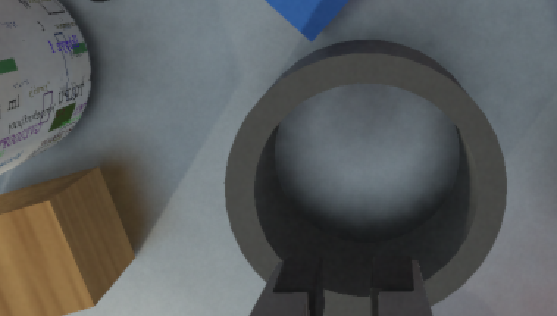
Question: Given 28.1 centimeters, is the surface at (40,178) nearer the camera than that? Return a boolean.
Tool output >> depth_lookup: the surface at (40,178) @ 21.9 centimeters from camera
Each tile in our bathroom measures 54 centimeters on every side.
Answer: True.

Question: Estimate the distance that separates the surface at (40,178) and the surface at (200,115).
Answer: About 5.4 centimeters.

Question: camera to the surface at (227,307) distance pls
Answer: About 22.3 centimeters.

